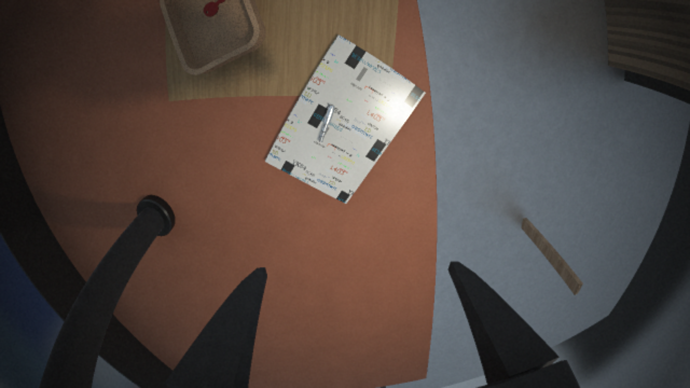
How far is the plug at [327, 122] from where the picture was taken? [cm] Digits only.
38.3
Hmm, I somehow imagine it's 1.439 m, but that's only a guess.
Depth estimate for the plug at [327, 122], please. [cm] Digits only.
38.3
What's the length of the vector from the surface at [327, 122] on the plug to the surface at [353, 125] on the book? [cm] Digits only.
4
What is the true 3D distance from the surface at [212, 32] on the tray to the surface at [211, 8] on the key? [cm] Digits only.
4
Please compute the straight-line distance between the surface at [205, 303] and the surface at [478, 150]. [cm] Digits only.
151
